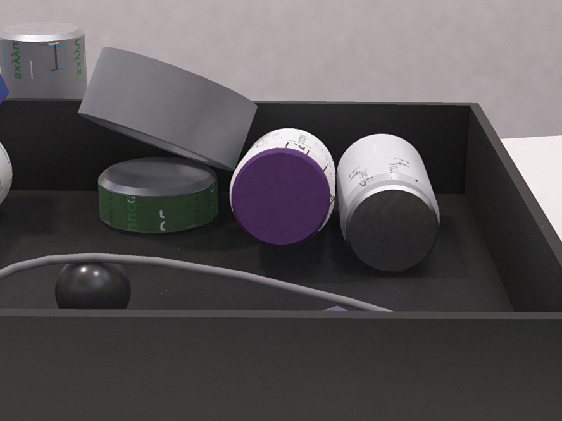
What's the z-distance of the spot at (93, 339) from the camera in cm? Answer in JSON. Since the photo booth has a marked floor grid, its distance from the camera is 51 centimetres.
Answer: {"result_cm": 51}
